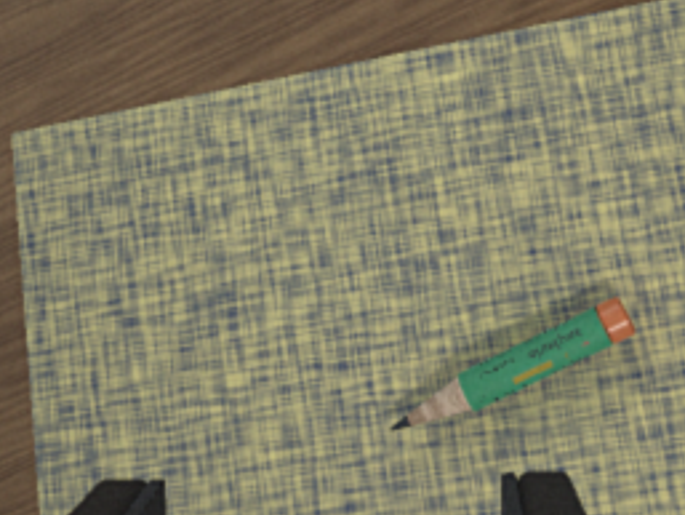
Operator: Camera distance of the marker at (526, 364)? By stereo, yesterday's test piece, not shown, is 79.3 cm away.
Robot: 34 cm
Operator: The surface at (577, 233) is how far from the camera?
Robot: 35 cm
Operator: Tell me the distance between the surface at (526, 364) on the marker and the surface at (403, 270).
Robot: 5.9 cm
